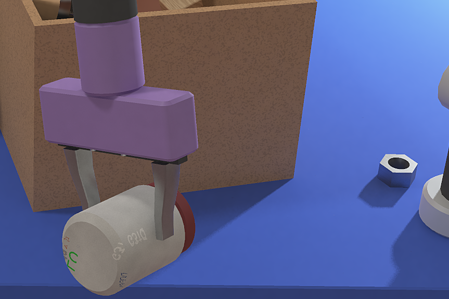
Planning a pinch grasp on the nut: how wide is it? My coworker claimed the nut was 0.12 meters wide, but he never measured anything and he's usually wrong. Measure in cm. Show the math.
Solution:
Distance from the camera: about 143.0 cm
Opposite edges: (378, 167), (415, 174)
Apparent size = sqrt((415 - 378)^2 + (174 - 167)^2) = 38 px
Focal length: about 1270 px
Physical size = distance from the camera * apparent size / focal length = 143.0 * 38 / 1270 = 4.3 cm
